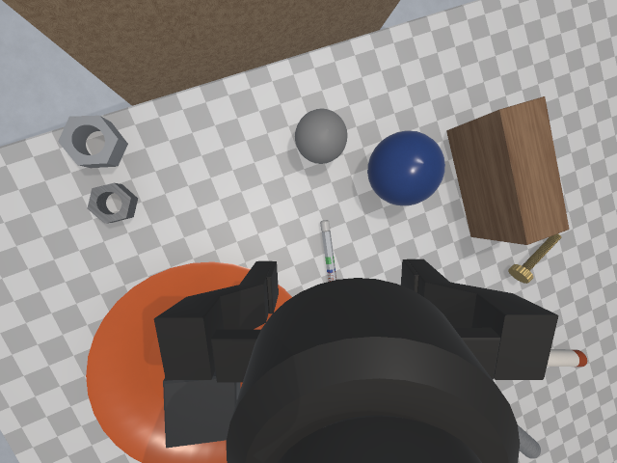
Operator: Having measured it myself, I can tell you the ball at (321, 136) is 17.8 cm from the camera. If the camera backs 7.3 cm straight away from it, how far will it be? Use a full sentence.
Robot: It works out to 25.1 cm.
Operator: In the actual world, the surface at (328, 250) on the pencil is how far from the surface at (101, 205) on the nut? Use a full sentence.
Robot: In the real scene, the surface at (328, 250) on the pencil and the surface at (101, 205) on the nut are separated by 14.9 cm, point to point.
